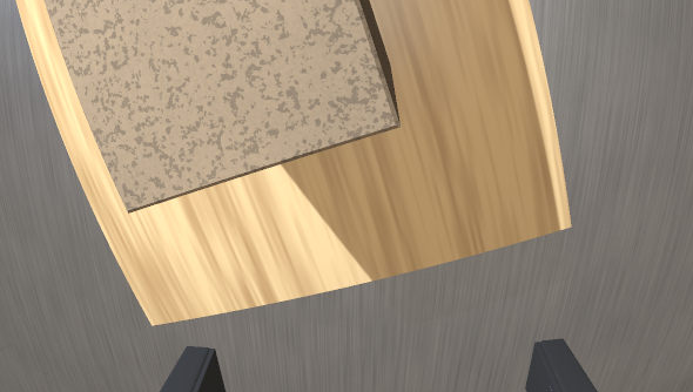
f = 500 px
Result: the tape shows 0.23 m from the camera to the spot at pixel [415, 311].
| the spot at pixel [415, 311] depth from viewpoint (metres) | 0.23 |
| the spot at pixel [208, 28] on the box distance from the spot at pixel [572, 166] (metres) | 0.167 |
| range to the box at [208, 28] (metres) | 0.088 |
